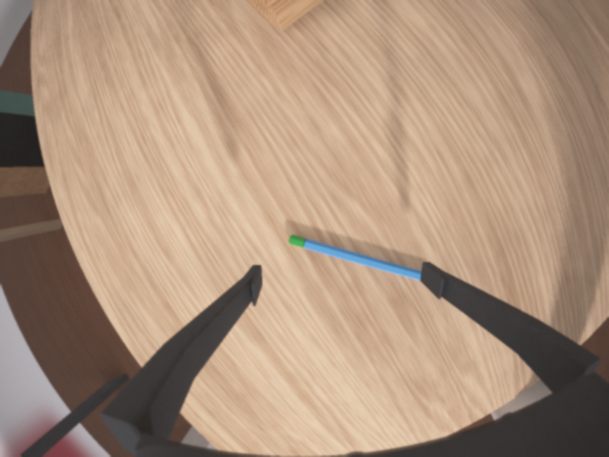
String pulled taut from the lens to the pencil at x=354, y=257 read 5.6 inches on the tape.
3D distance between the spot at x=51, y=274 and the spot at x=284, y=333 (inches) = 79.3
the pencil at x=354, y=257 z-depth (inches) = 5.6
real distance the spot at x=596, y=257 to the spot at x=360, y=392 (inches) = 8.5
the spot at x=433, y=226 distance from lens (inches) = 5.4
